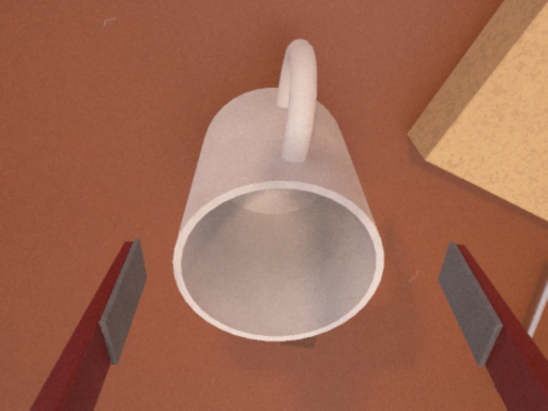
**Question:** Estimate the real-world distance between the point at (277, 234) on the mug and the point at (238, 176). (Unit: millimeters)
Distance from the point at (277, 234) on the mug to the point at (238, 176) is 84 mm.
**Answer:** The straight-line distance between the point at (277, 234) on the mug and the point at (238, 176) is 84 mm.

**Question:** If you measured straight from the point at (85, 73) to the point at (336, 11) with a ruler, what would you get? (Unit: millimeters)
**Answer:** As the crow flies, the point at (85, 73) to the point at (336, 11) is 109 mm.

